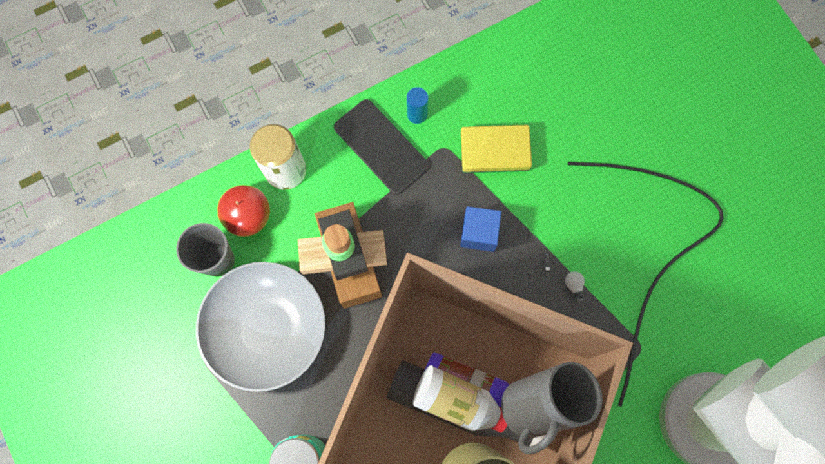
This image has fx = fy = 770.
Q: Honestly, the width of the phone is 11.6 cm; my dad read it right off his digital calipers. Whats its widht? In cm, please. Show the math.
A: Physical span = 11.6 cm, as given
There's nothing to calculate: the width is 11.6 cm.
